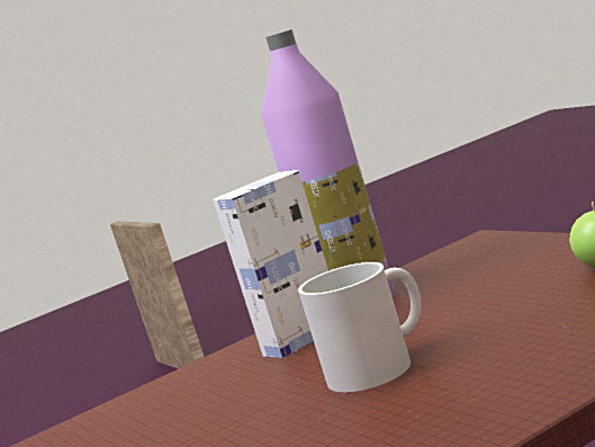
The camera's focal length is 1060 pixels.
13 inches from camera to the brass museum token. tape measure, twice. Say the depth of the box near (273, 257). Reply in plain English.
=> The box near (273, 257) is at a depth of 42 inches.
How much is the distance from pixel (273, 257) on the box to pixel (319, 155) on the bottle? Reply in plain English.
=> The 3D distance between pixel (273, 257) on the box and pixel (319, 155) on the bottle comes to 5 inches.
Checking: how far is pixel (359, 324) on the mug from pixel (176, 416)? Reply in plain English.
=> Between pixel (359, 324) on the mug and pixel (176, 416), the distance is 8 inches.
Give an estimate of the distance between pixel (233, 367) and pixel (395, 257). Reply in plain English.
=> The Euclidean distance from pixel (233, 367) to pixel (395, 257) measures 132 inches.
